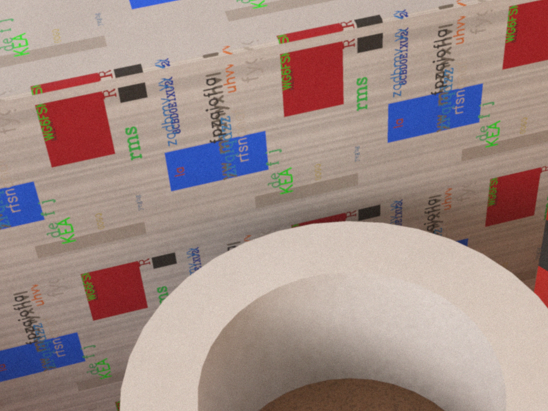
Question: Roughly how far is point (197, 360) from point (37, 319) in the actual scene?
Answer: 74 mm

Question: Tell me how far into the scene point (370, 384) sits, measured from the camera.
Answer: 334 mm

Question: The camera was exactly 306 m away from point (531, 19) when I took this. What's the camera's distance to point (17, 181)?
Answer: 298 mm

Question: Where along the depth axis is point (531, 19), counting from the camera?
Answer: Roughly 306 mm. The 306 m figure must have the wrong number or unit.

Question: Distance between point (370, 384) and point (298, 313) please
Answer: 39 mm

